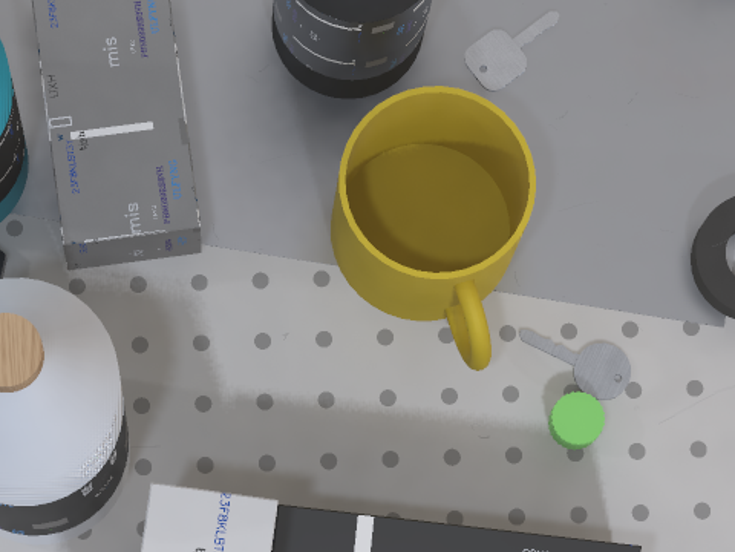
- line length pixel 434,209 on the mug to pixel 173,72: 0.15 m
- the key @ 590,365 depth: 1.76 m
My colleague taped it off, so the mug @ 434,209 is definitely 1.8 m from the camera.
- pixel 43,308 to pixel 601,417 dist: 0.36 m
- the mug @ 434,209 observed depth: 1.8 m
